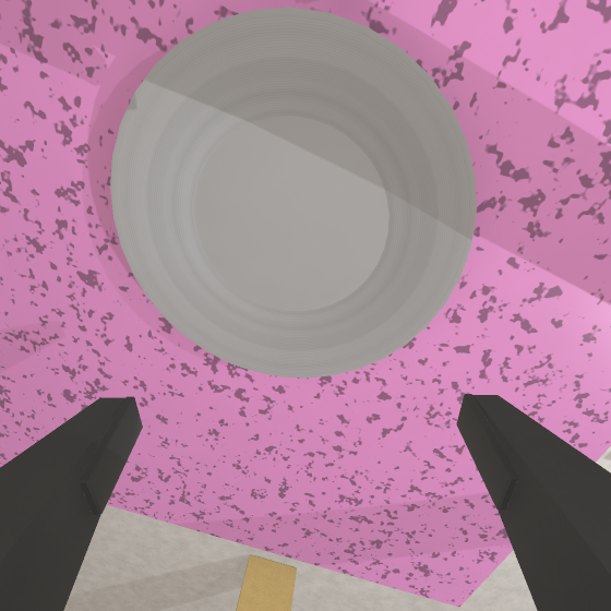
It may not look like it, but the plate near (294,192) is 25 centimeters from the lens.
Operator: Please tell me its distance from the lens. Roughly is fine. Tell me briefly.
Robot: Using the given value, 25 centimeters.
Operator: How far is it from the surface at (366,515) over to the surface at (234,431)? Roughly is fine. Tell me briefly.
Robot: Straight line: 16 centimeters.
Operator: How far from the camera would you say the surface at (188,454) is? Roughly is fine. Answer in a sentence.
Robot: That's 38 centimeters.
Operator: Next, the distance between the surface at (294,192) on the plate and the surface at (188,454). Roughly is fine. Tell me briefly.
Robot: Straight line: 28 centimeters.
